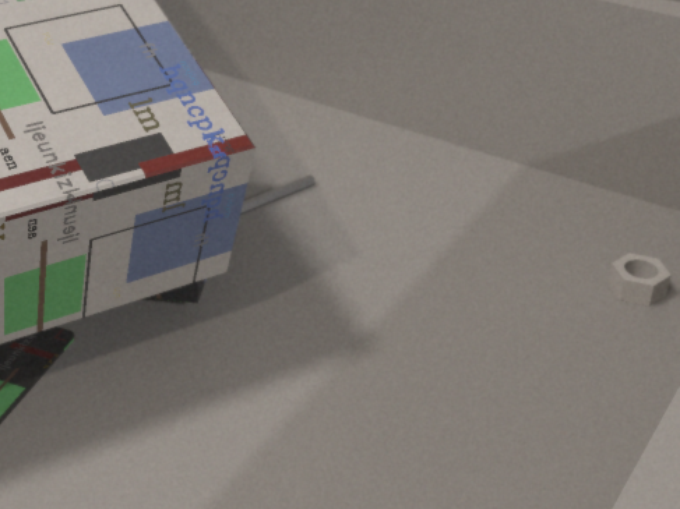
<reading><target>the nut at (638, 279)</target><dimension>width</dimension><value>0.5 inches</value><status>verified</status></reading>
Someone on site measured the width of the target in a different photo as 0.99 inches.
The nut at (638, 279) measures 0.5 inches across.
